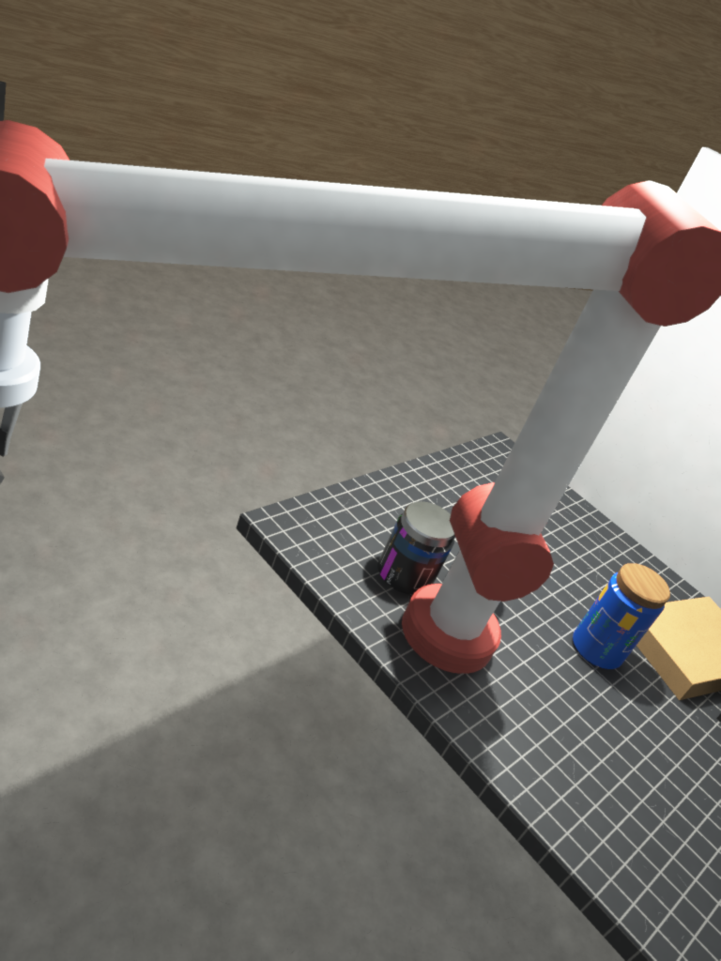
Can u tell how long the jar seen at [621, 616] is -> About 0.142 m
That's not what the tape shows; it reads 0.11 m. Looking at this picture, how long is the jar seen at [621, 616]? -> 0.11 m
